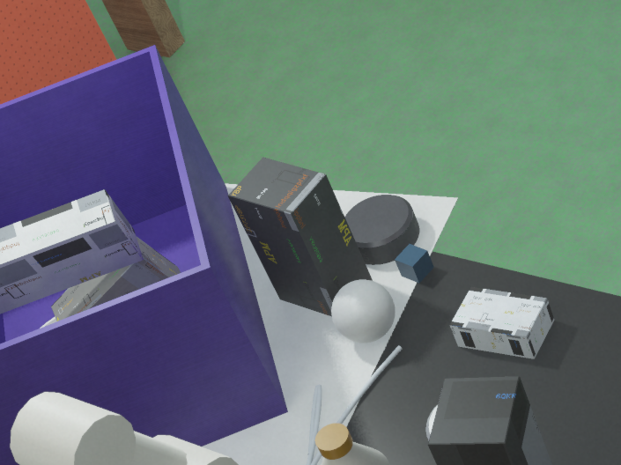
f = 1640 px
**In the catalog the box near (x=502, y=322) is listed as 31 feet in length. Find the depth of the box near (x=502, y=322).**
5.5 feet

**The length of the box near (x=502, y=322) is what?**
It looks closer to 0.3 feet, so I'd double-check that 31 feet.

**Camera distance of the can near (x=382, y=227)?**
6 feet

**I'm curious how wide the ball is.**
0.2 feet

